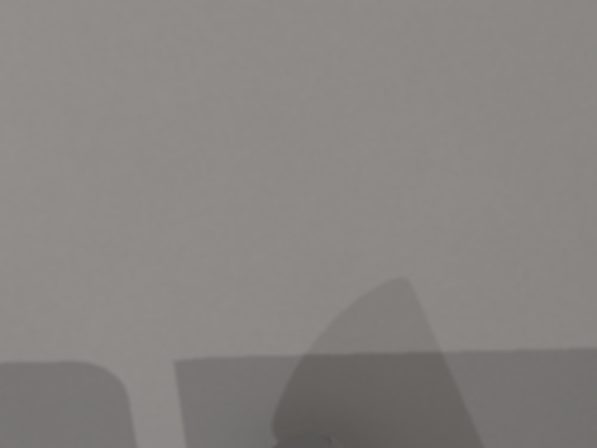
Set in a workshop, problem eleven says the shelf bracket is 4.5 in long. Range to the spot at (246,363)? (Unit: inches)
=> 3.5 in
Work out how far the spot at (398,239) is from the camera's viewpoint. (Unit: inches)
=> 3.2 in
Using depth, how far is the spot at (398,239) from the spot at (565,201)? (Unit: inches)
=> 0.6 in
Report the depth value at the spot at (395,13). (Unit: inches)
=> 2.9 in
